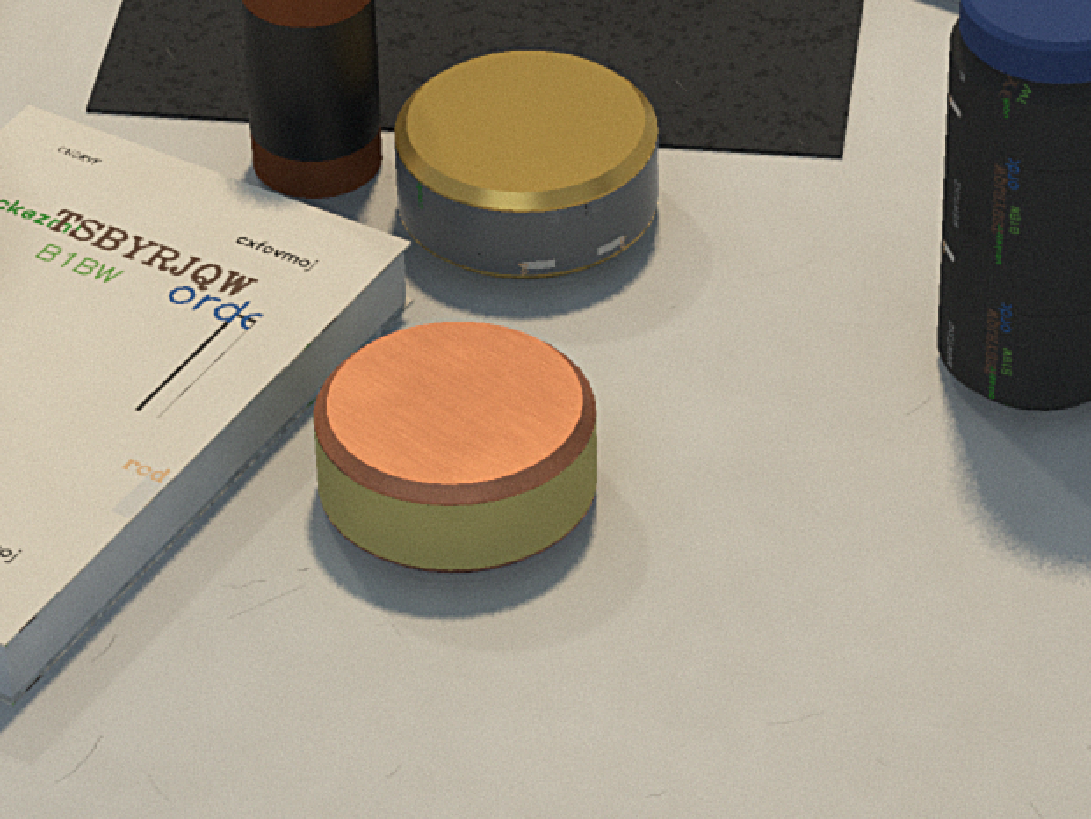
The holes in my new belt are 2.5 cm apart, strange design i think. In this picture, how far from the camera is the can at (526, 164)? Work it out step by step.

Actual span ≈ 8.4 cm
Endpoints: (396, 165), (657, 165)
Span in pixels = 657 - 396 = 261 px
Focal length ≈ 4920 px
Depth = focal length · actual span / span in pixels = 4920 · 8.4 / 261 = 158.3 cm
